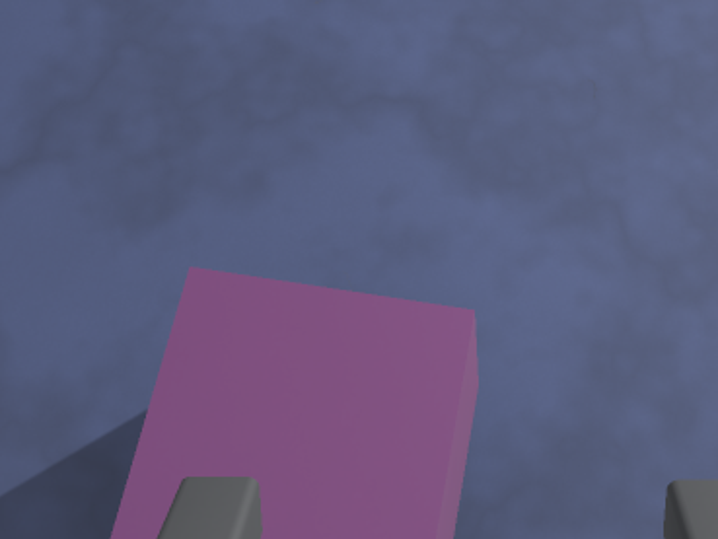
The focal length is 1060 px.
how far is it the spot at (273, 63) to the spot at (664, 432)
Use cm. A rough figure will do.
12 centimeters
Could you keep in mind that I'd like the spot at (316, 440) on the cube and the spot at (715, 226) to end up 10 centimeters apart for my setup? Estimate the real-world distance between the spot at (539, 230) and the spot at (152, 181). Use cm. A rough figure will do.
9 centimeters
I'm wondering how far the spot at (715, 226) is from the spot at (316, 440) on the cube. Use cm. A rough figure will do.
11 centimeters
